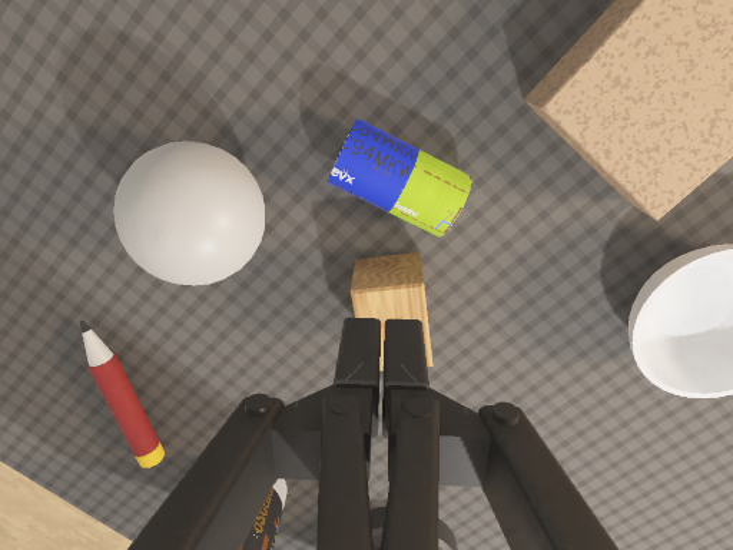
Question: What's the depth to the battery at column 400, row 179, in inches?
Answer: 8.8

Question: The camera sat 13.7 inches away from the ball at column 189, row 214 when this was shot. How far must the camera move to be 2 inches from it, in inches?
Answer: 11.7

